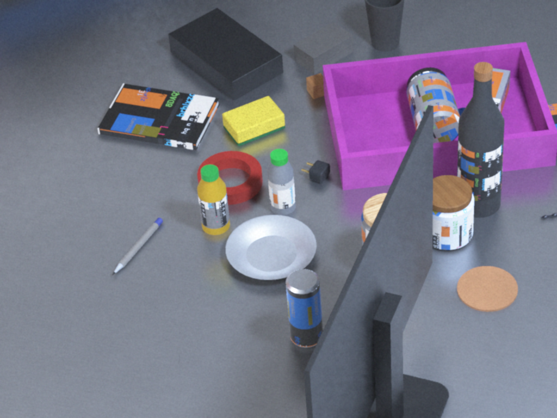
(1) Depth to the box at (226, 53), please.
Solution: 10.3 ft
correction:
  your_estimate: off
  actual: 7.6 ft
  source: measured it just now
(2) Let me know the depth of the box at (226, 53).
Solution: 7.6 ft
